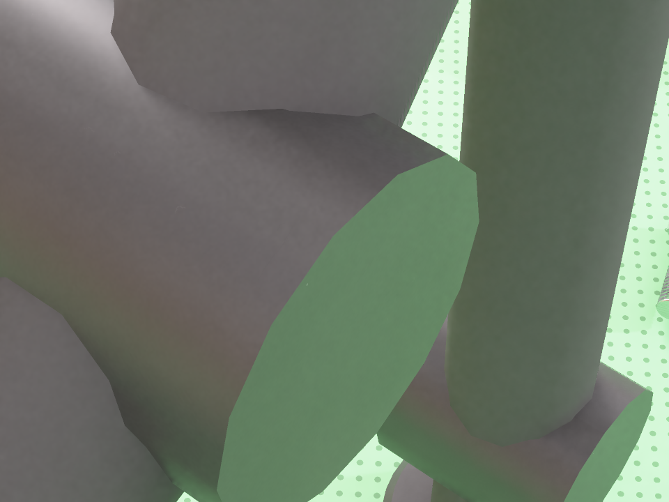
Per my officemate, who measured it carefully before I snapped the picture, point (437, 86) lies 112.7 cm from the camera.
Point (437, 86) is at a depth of 112.7 cm.
